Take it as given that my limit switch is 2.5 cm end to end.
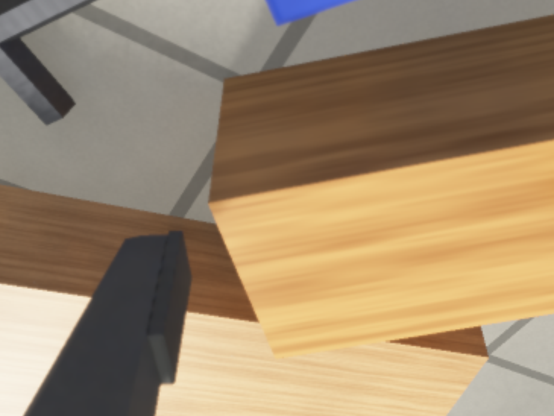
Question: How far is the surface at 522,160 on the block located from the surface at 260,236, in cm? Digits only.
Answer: 4.4

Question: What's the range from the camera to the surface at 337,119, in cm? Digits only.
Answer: 12.2

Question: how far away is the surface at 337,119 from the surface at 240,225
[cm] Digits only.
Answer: 2.5

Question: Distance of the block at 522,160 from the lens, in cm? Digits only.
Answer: 10.7

